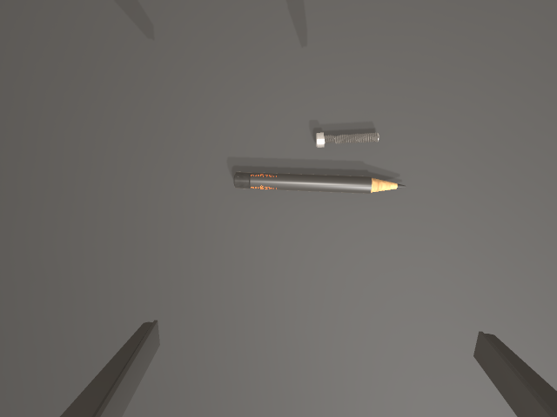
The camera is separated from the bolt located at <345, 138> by 29.1 cm.
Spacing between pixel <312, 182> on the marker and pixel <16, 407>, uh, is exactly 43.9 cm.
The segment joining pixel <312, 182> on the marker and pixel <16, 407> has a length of 43.9 cm.
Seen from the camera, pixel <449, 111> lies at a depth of 28.7 cm.
